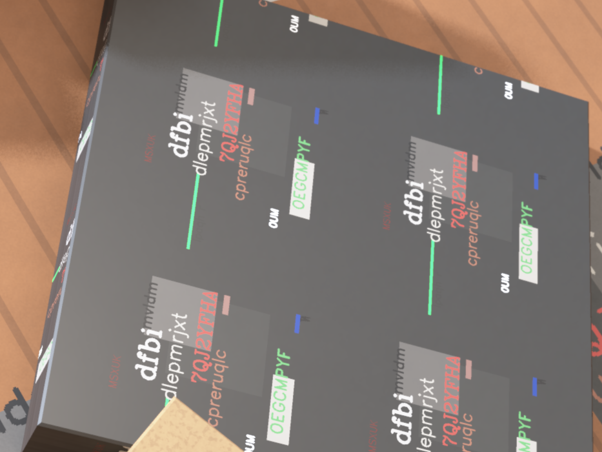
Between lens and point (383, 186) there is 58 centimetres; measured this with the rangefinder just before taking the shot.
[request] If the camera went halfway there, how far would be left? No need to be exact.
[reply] 29 centimetres
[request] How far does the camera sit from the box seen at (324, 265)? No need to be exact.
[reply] 56 centimetres
